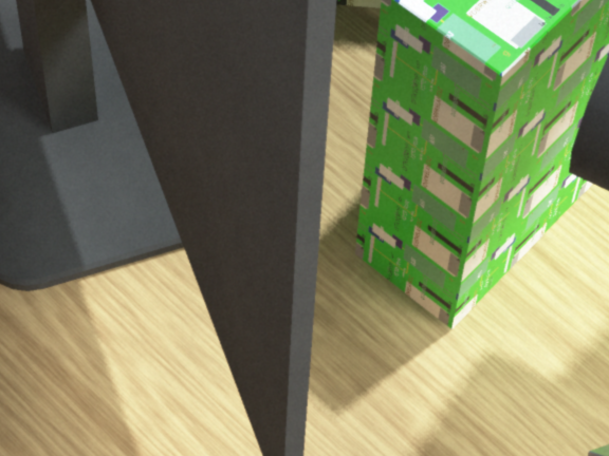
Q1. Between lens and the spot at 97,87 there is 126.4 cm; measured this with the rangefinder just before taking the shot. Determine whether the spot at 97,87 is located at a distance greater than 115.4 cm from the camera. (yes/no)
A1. Yes.

